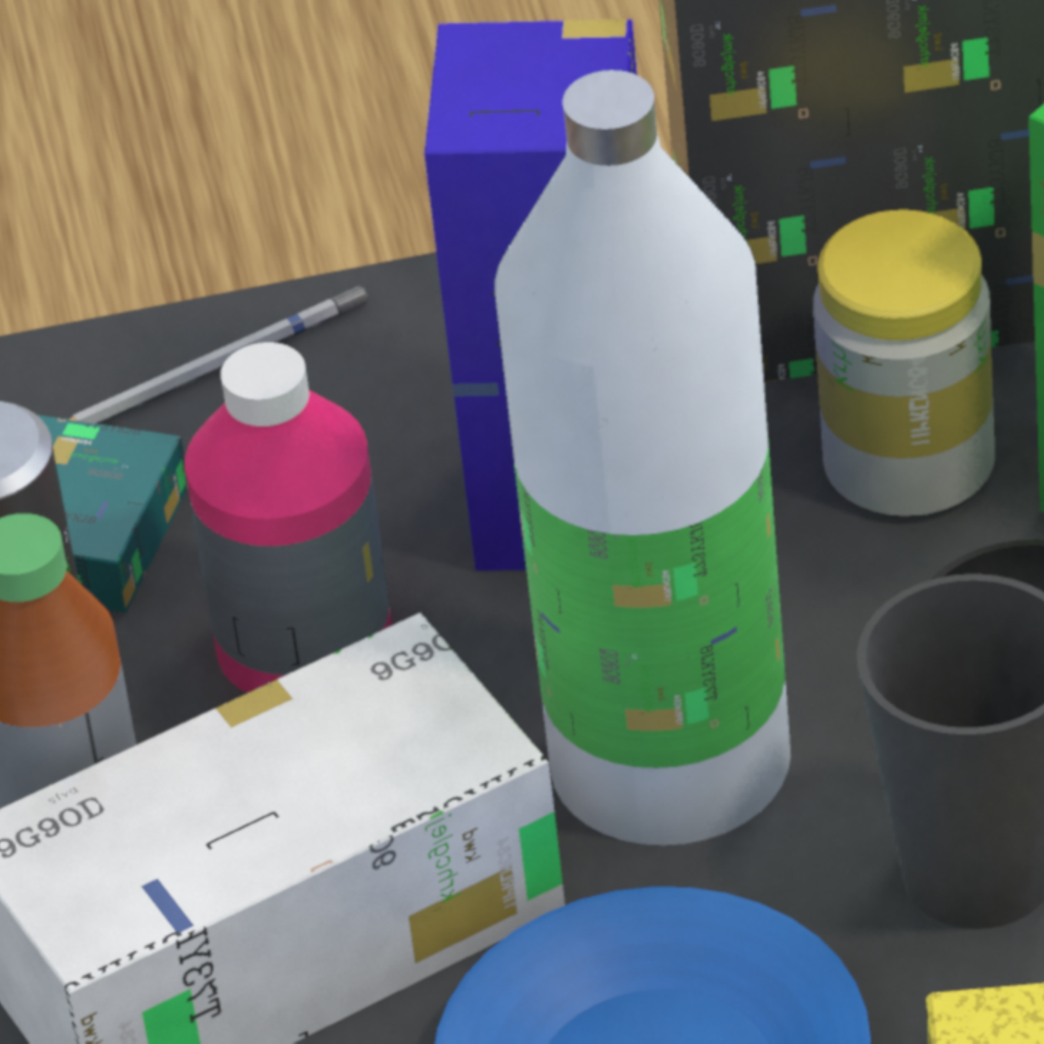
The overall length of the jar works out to 0.12 metres.
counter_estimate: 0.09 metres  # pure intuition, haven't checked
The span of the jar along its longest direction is 0.12 metres.
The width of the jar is 0.06 metres.
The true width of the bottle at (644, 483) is 0.09 metres.
